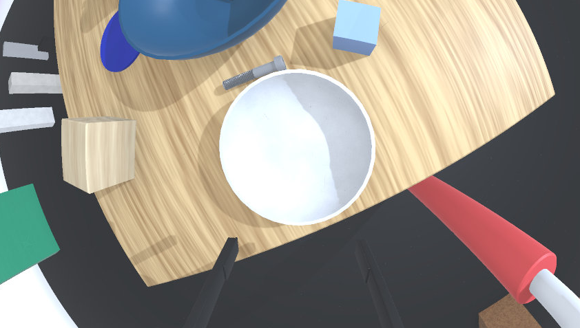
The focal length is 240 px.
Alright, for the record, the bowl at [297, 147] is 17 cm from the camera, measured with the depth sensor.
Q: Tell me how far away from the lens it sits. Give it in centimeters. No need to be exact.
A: 17 cm.
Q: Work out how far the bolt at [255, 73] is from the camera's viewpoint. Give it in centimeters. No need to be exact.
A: Approx. 16 cm.
